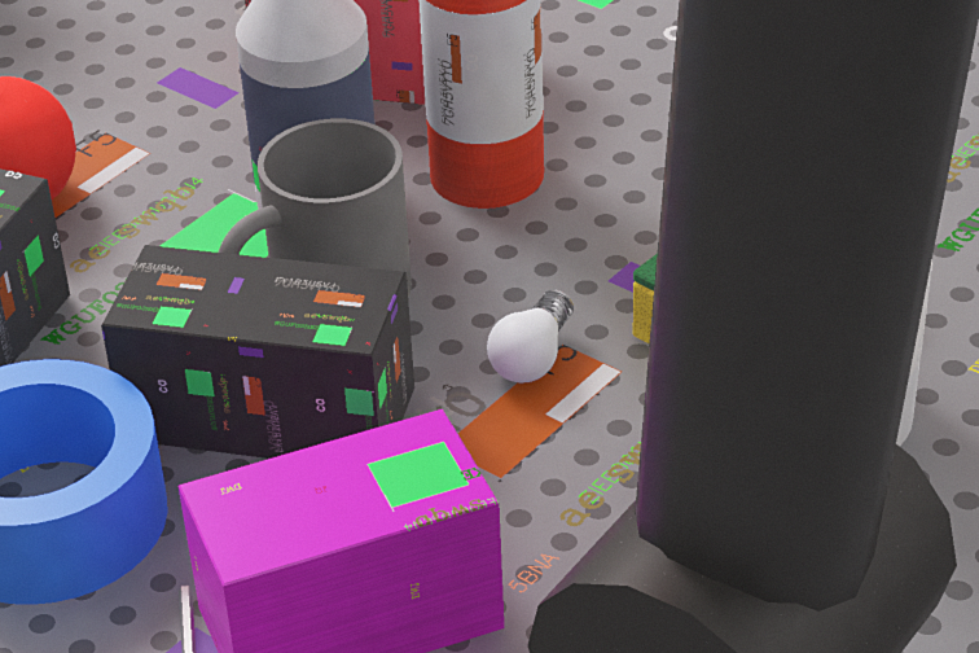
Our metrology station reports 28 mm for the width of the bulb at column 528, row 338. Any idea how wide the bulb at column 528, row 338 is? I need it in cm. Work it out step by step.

True size = 2.8 cm (your figure)
Answer: 2.8 cm
